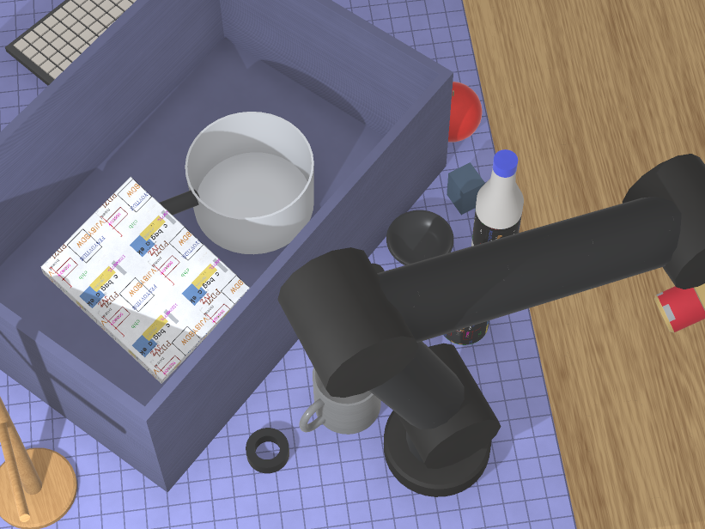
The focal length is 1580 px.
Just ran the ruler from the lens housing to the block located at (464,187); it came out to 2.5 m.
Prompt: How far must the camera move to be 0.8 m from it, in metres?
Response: 1.7 m

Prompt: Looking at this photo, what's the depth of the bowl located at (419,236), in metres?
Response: approx. 2.5 m

